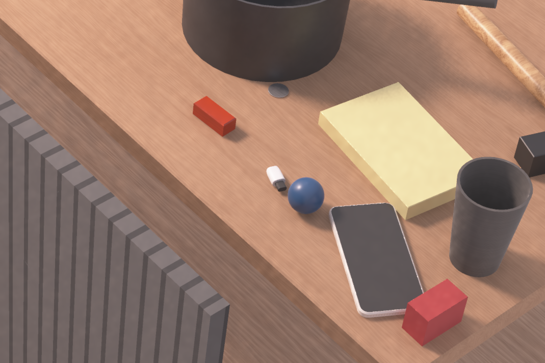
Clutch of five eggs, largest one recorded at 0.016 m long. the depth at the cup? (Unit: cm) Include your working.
Real span ≈ 12.9 cm
Endpoints: (485, 276), (497, 157)
Span in the image = sqrt((497 - 485)^2 + (276 - 157)^2) = 120 px
Focal length ≈ 1760 px
Distance = focal length * real span / span in the image = 1760 * 12.9 / 120 = 189.2 cm
